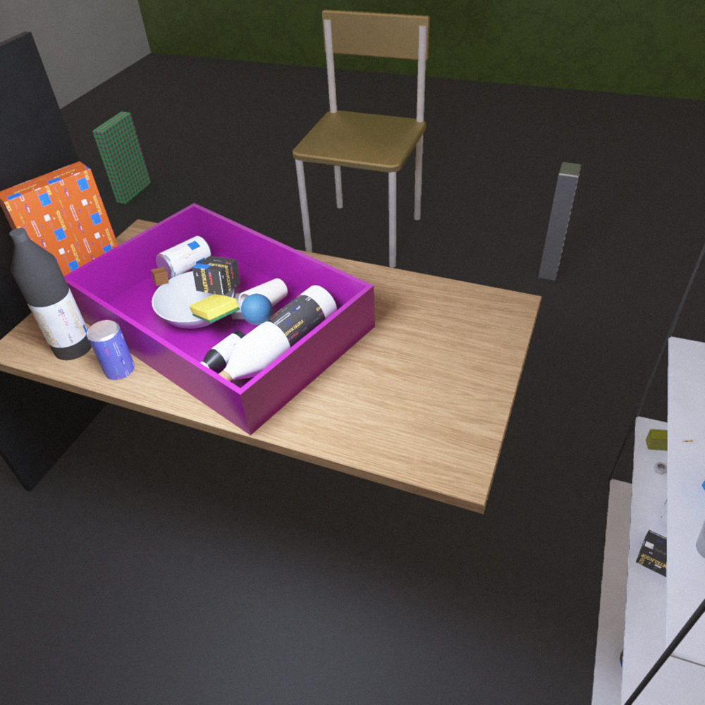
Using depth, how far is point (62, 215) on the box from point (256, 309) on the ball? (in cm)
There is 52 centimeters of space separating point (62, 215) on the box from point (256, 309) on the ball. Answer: 52
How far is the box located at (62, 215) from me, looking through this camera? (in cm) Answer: 143
